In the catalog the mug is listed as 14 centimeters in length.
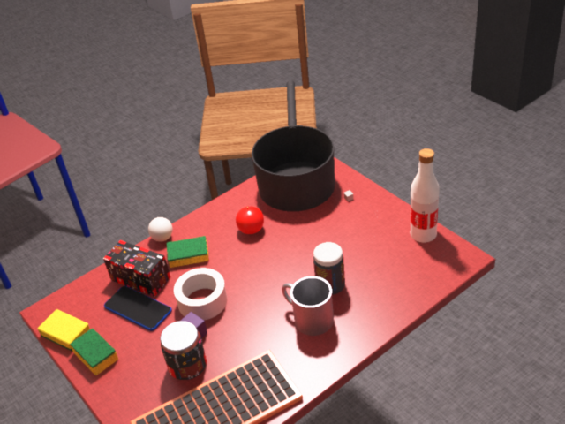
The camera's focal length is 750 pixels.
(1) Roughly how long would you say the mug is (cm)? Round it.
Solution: 14 centimeters.
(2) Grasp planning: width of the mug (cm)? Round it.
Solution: 10 centimeters.
